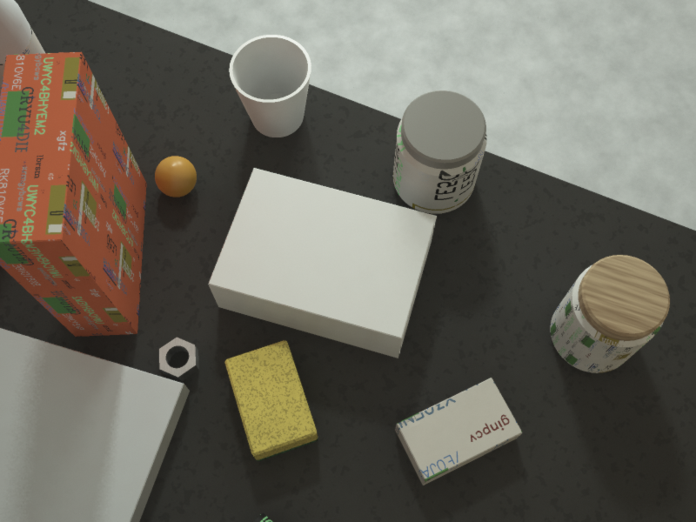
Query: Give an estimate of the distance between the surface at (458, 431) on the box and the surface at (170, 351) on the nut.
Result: ~264 mm
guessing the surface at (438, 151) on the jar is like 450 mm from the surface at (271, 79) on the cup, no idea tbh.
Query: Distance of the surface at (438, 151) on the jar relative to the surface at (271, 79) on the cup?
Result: 218 mm
